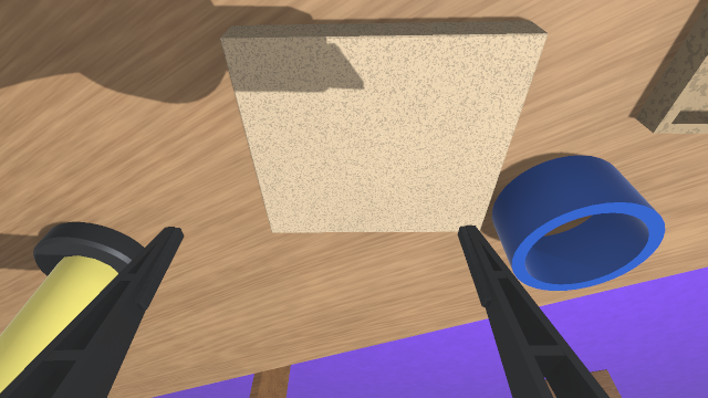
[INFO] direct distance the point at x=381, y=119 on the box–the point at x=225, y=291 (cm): 26.1
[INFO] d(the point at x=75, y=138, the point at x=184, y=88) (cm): 9.3
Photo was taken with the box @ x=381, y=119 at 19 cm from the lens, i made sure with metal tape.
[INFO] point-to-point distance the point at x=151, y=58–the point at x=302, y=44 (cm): 9.4
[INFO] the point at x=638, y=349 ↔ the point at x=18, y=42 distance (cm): 289.6
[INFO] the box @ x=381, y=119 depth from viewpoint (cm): 19
